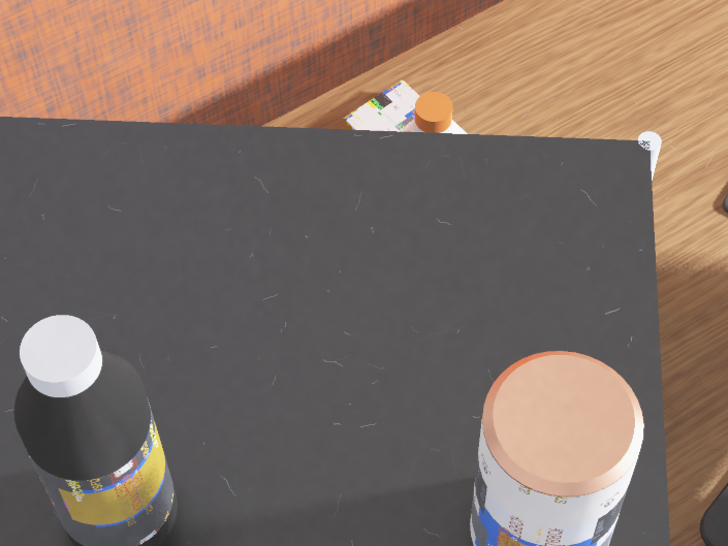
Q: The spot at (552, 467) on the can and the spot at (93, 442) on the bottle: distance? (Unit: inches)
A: About 7.3 inches, straight-line.
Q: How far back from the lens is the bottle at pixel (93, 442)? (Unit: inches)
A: Roughly 24.5 inches from the viewpoint.
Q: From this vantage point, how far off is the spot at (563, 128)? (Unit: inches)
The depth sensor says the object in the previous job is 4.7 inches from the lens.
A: Estimated at 62.3 inches.
